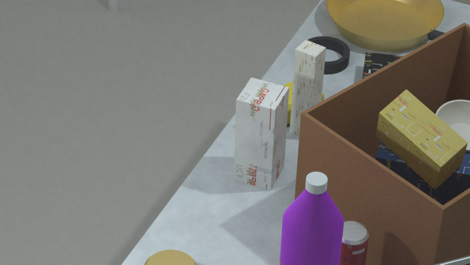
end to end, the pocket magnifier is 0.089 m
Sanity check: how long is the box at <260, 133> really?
0.19 m
